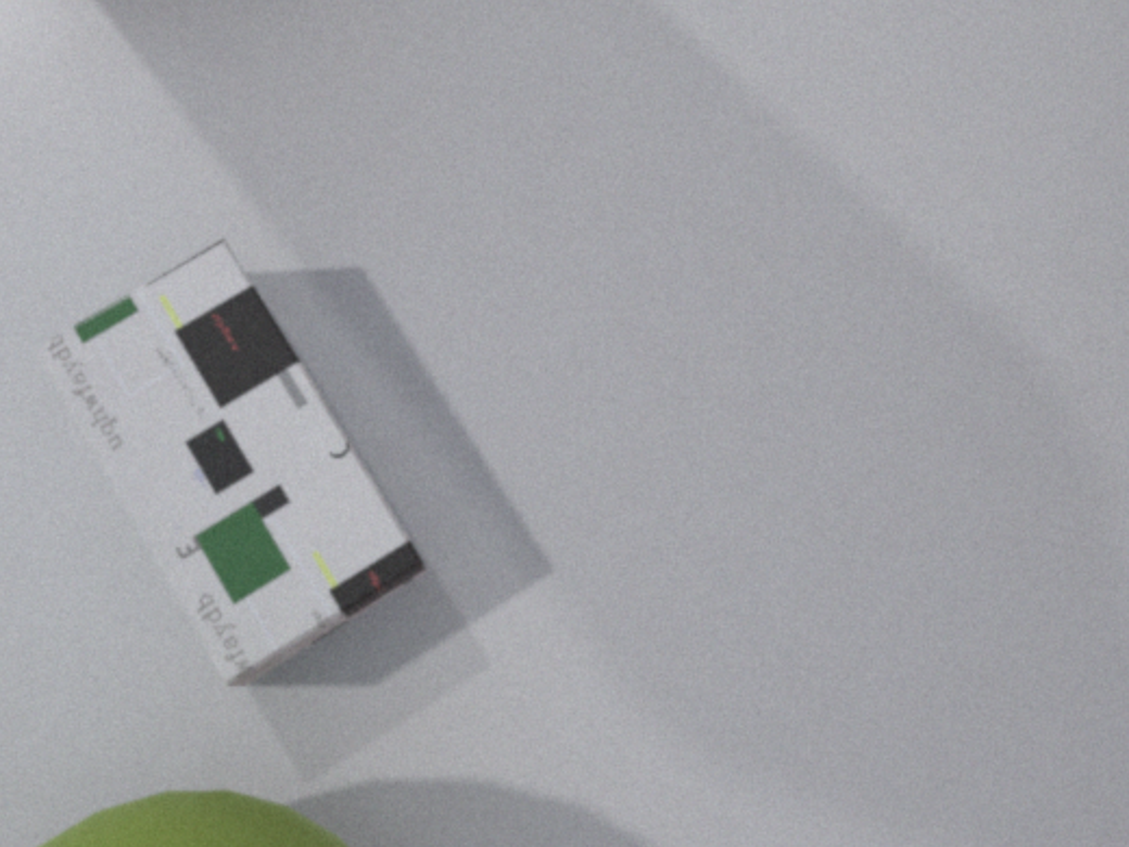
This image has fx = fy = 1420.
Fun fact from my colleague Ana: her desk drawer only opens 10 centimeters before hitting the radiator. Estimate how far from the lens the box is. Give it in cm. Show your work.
Real size ≈ 7.6 cm
Edges: (132, 294), (329, 631)
Size in the image = √((329 - 132)² + (631 - 294)²) = 390 px
Distance from the camera = focal length × real size / size in the image = 1420 × 7.6 / 390 = 27.7 cm
